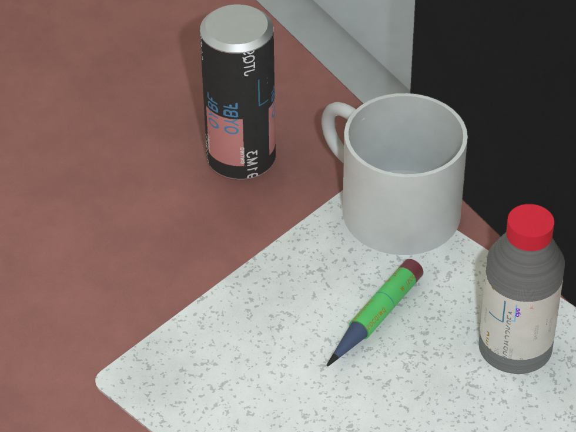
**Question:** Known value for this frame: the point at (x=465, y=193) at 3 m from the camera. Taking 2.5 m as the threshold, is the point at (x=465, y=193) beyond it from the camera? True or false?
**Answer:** true

